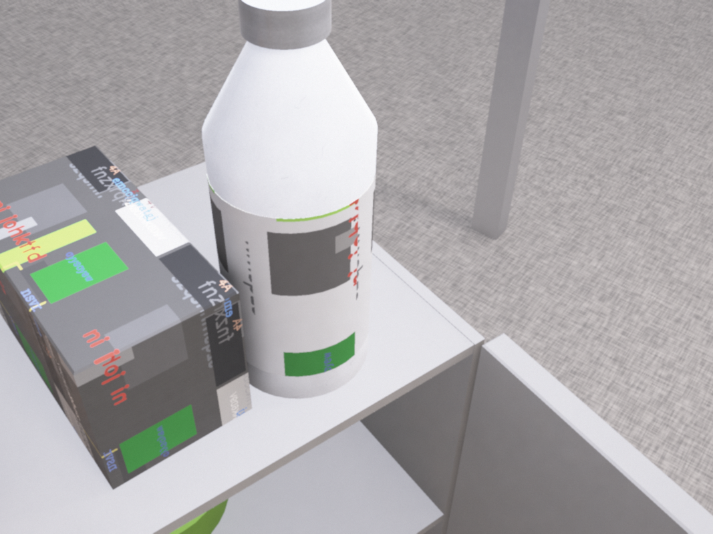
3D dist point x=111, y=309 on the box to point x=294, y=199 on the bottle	78 millimetres
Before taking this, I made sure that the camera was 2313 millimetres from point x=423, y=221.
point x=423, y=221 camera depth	2313 millimetres
